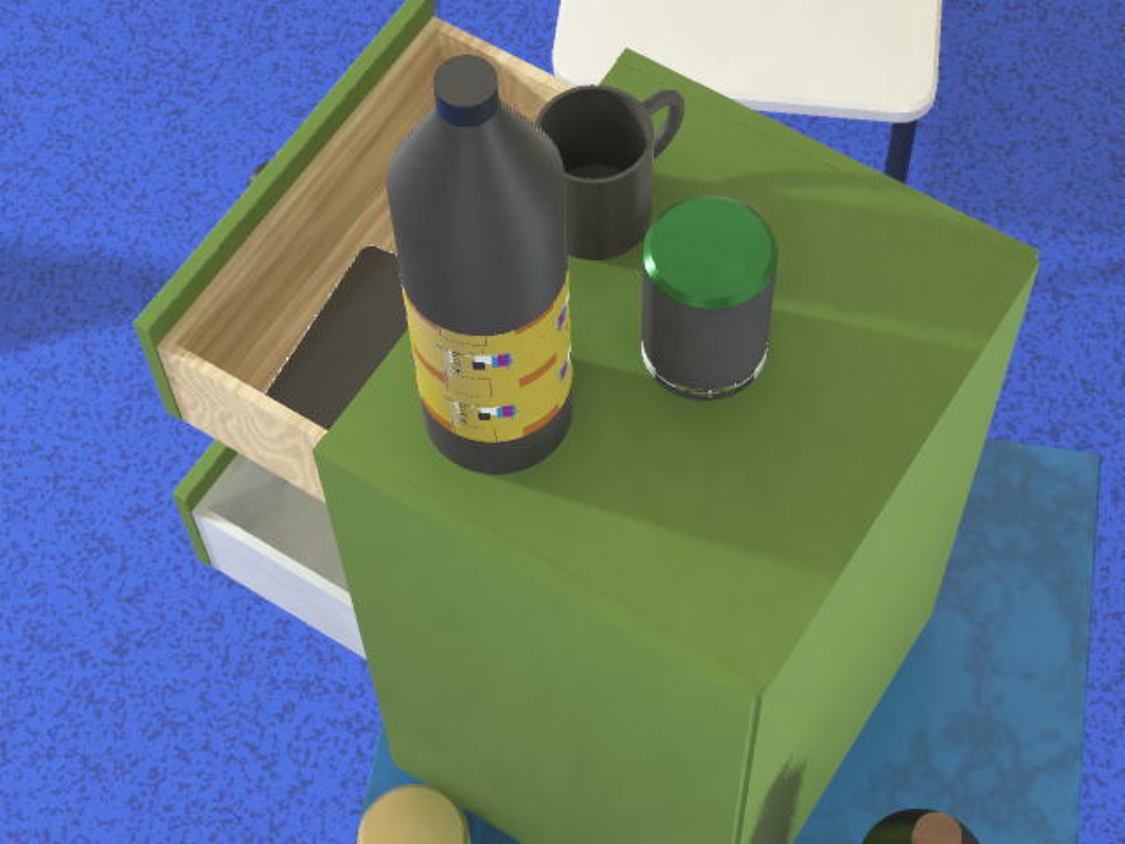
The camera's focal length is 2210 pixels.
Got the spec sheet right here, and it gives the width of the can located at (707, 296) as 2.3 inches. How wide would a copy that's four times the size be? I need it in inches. 9.2 inches
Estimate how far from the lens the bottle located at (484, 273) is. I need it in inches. 34.7 inches
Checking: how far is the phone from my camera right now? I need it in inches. 46.6 inches
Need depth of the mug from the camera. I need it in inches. 43.3 inches
